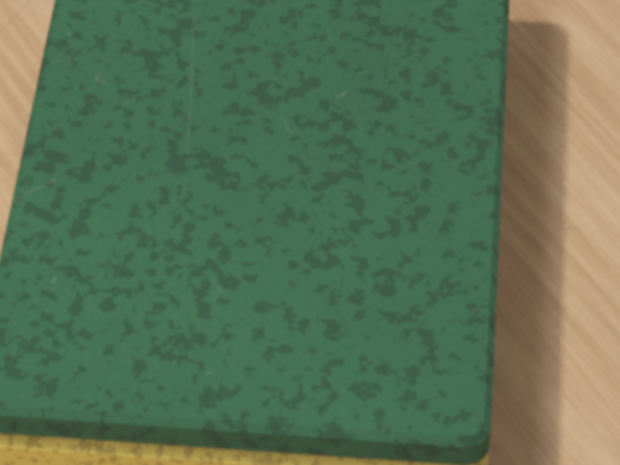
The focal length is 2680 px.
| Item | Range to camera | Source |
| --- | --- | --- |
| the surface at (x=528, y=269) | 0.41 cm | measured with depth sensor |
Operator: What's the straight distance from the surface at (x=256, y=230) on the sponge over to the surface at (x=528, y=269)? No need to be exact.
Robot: 0.05m
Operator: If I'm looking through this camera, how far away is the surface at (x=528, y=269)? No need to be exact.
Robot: Roughly 0.41m. The 0.41 cm figure must have the wrong number or unit.
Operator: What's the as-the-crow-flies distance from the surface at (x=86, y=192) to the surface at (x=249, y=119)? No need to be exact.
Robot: 0.03m
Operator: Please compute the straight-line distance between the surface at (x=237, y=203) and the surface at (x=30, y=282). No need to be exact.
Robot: 0.03m
